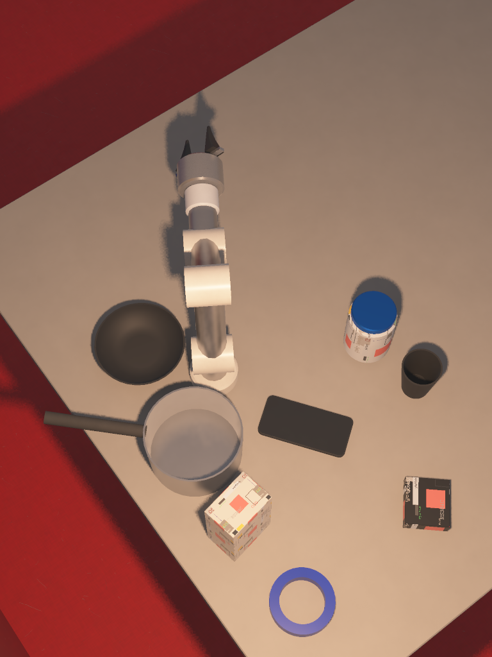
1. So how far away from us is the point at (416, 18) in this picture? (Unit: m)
It's roughly 2.26 meters from the lens.
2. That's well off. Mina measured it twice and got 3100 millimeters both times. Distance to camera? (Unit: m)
From what you told me, 3.1 meters.
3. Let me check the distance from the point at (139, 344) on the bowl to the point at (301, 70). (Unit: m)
It comes to 0.98 meters.
